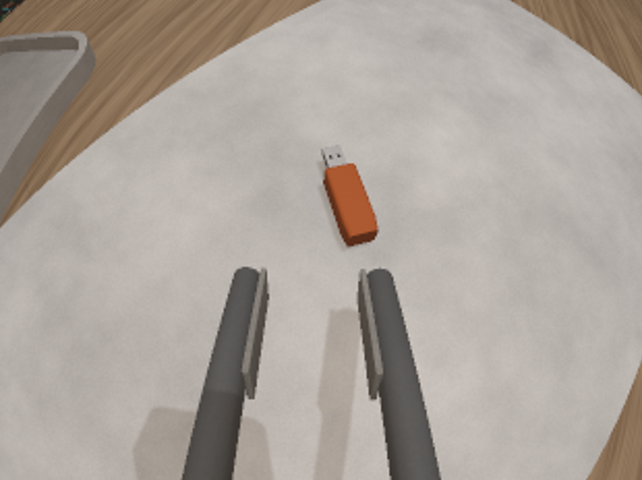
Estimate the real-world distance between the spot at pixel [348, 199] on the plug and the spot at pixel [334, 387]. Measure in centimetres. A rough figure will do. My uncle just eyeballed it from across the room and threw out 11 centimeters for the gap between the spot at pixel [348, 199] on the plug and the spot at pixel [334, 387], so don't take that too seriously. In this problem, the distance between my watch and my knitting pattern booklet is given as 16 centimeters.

7

